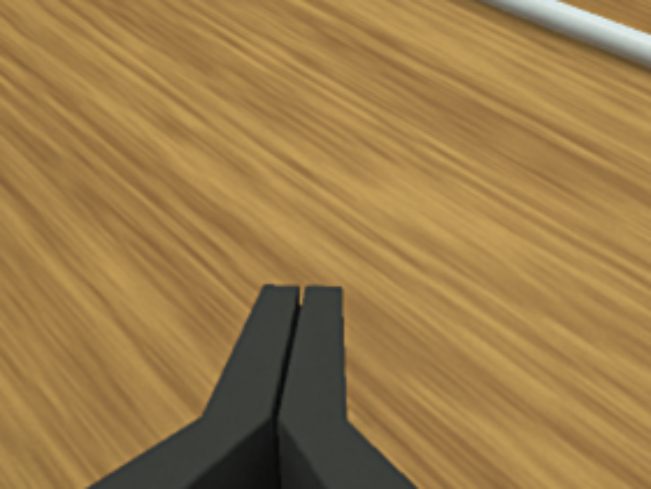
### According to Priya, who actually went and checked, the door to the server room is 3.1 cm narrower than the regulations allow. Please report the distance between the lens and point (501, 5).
Measured from the camera, point (501, 5) is 18.3 cm away.

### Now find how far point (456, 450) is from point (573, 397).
Taking depth into account, point (573, 397) and point (456, 450) are 2.4 cm apart.

